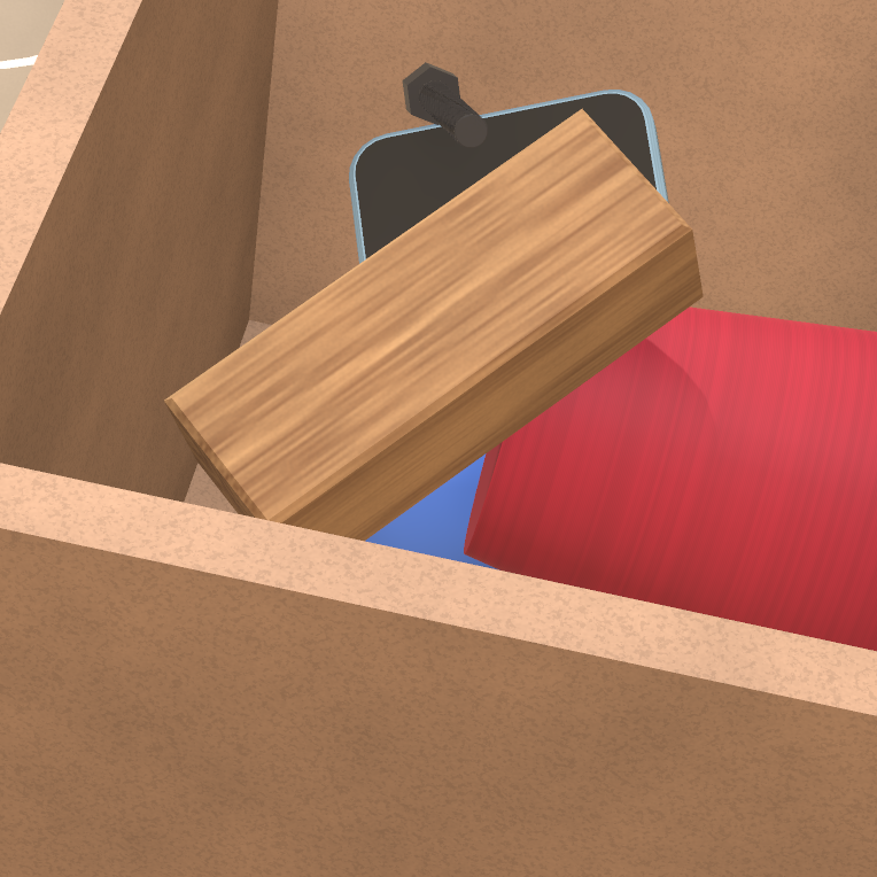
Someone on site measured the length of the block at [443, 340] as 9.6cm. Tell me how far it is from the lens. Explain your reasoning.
Physical size = 9.6 cm (as stated)
Endpoints: (225, 497), (660, 194)
Size in pixels = sqrt((660 - 225)^2 + (497 - 194)^2) = 530 px
Focal length ≈ 2930 px
Depth = focal length * physical size / size in pixels = 2930 * 9.6 / 530 = 53.1 cm
